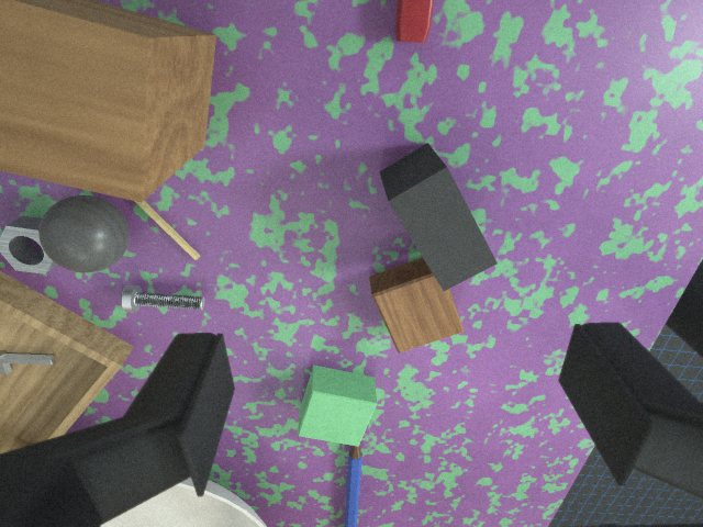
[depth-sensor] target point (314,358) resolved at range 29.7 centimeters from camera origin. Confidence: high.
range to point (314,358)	29.7 centimeters.
